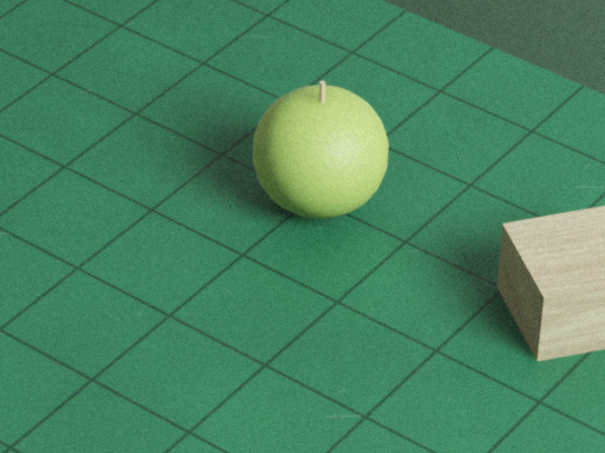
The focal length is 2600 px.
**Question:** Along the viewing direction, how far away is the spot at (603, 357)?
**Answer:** approx. 110.7 centimetres

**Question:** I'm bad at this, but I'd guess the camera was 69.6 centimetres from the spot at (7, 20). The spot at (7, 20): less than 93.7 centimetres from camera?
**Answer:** no

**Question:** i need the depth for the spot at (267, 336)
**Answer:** approx. 111.3 centimetres

